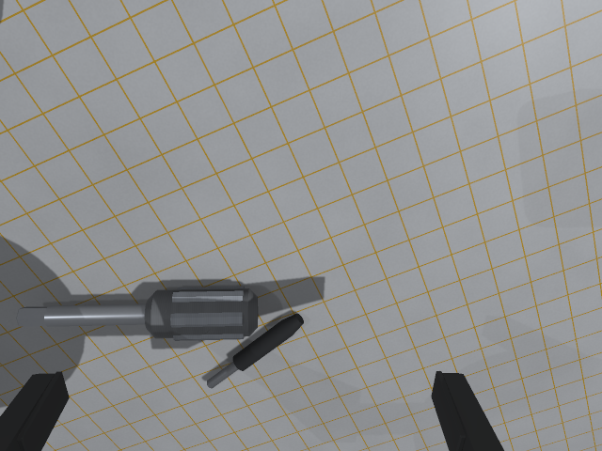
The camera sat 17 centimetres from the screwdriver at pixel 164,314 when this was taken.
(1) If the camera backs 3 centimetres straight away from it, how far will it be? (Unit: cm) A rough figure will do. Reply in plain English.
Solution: It works out to 20 centimetres.
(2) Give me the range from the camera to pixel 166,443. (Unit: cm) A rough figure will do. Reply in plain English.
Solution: The camera sees pixel 166,443 at a depth of 23 centimetres.
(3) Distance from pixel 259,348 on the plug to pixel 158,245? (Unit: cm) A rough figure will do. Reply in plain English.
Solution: The 3D distance between pixel 259,348 on the plug and pixel 158,245 comes to 6 centimetres.
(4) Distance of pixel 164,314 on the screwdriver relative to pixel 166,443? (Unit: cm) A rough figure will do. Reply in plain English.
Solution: A straight line from pixel 164,314 on the screwdriver to pixel 166,443 would be 9 centimetres long.
